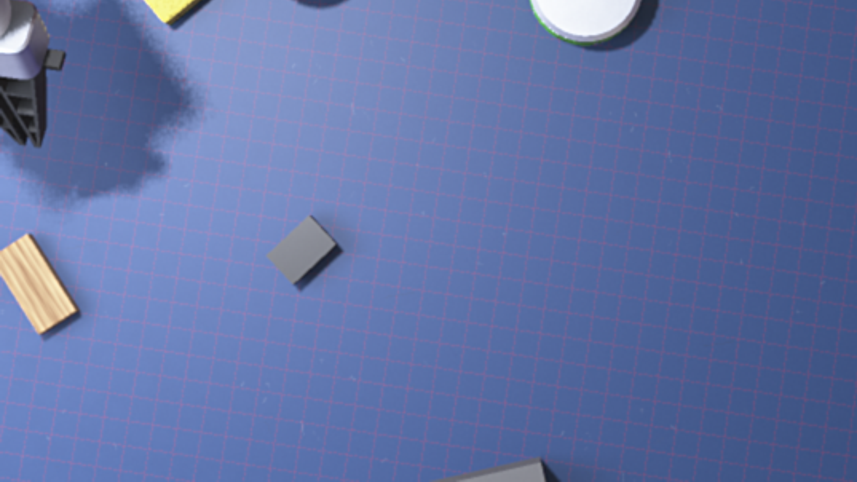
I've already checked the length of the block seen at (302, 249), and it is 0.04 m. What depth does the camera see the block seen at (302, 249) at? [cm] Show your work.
True size ≈ 4.0 cm (your figure)
Edges: (279, 270), (323, 230)
Apparent size = √((323 − 279)² + (270 − 230)²) = 59 px
Focal length ≈ 2020 px
Distance from the camera = focal length × true size / apparent size = 2020 × 4.0 / 59 = 136.9 cm
